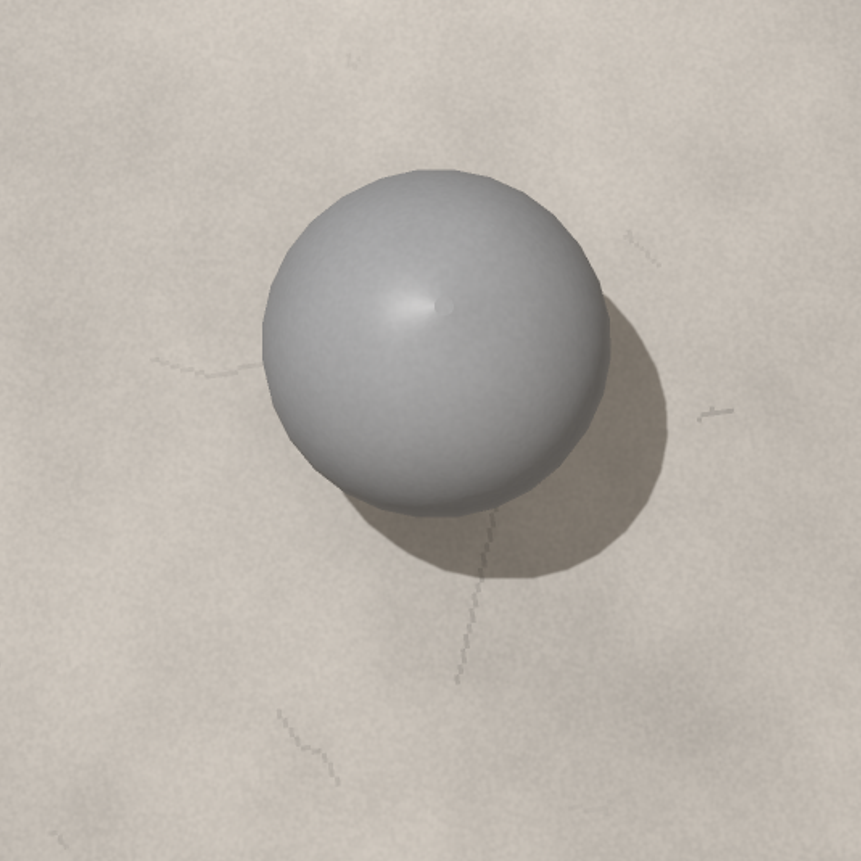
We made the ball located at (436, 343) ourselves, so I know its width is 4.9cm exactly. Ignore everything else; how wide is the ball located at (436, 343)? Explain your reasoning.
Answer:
Physical size = 4.9 cm (from the question)
There's nothing to calculate: the width is 4.9 cm.
